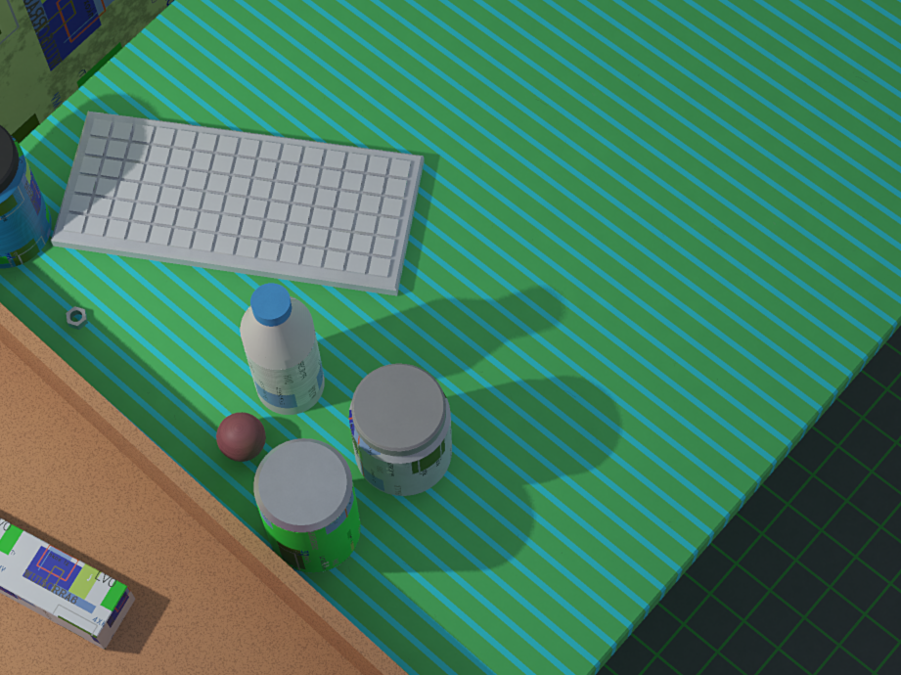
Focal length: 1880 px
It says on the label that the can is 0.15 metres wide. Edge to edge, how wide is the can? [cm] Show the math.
Real size ≈ 15.0 cm (given)
No estimate is needed, so the answer is 15.0 cm.
